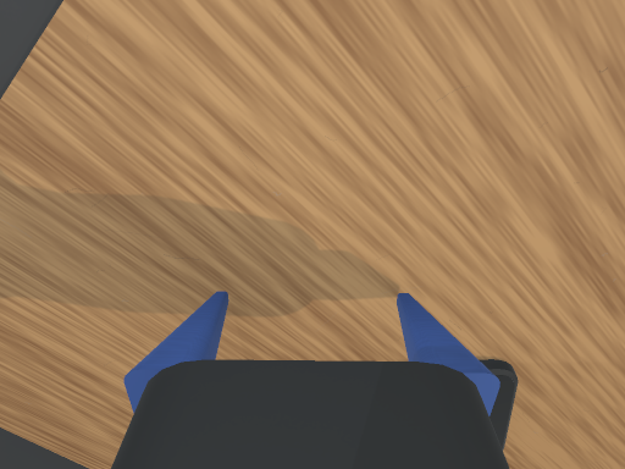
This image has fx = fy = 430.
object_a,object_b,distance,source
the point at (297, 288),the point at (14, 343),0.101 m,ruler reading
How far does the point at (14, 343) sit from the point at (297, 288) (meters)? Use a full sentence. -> Taking depth into account, the point at (297, 288) and the point at (14, 343) are 0.101 m apart.
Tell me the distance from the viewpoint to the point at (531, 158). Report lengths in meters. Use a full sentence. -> The point at (531, 158) is at a depth of 0.1 m.
